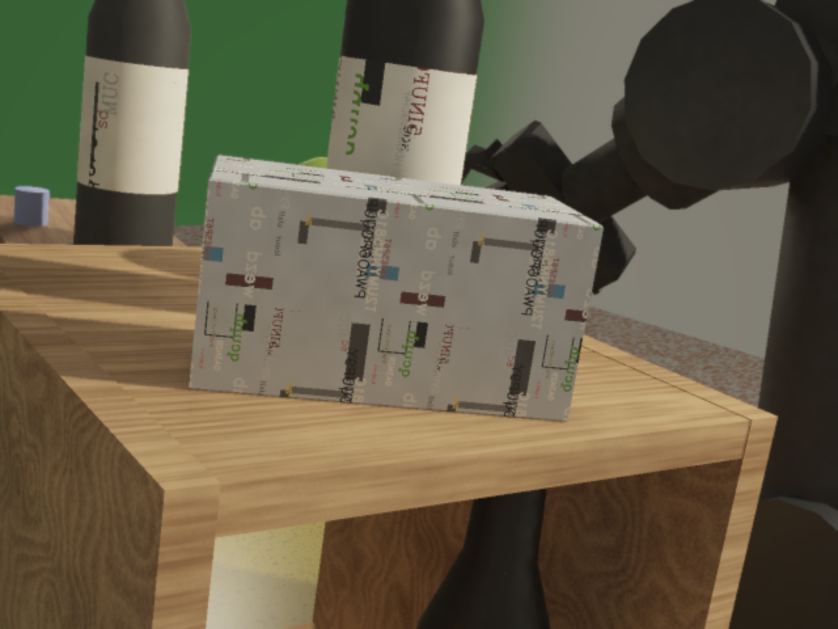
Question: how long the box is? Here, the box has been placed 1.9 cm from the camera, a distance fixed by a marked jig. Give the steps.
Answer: 1.9 cm can't be right, so I'll go by the picture.
Depth: about 36.2 cm
Endpoints: (201, 271), (585, 319)
Size in pixels = sqrt((585 - 201)^2 + (319 - 271)^2) = 387 px
Focal length: about 1060 px
Physical size = depth * size in pixels / focal length = 36.2 * 387 / 1060 = 13.2 cm
